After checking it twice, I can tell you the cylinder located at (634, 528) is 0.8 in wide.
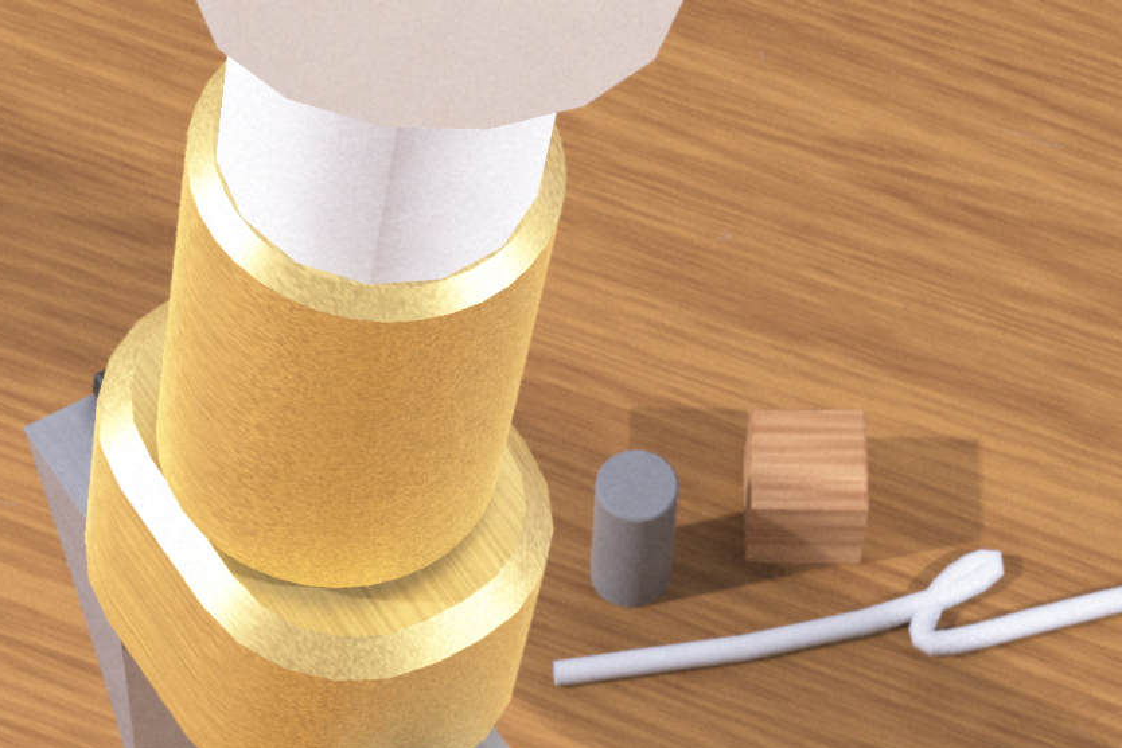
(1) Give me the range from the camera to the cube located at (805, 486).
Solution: about 45.4 in
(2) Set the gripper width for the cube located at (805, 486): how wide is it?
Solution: about 1.2 in
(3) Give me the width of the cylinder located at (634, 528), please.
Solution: 0.8 in
